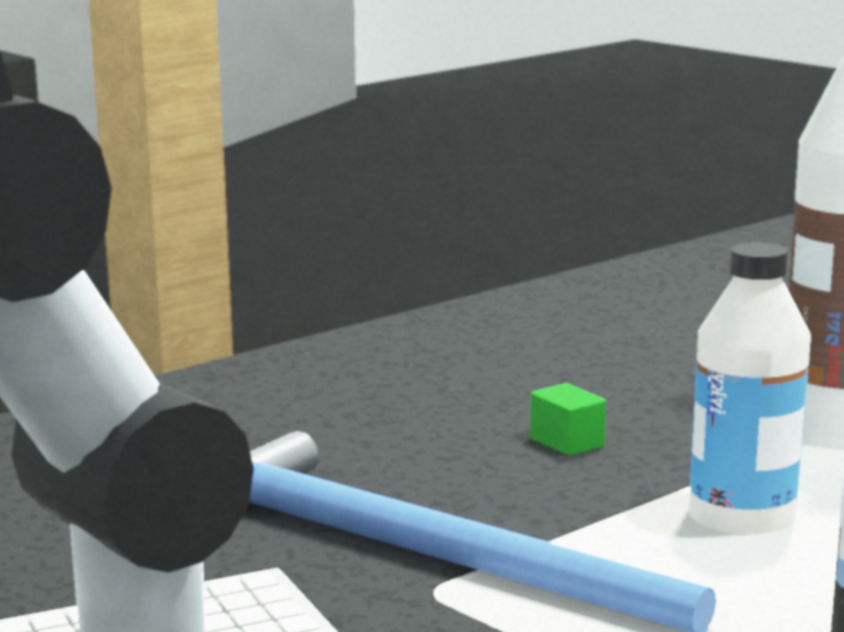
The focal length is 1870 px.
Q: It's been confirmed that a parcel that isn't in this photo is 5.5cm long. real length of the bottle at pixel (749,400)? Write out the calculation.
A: Depth ≈ 103.8 cm
Endpoints: (740, 533), (760, 242)
Span in the image = √((760 − 740)² + (533 − 242)²) = 292 px
Physical span = depth × span in the image / focal length = 103.8 × 292 / 1870 = 16.2 cm
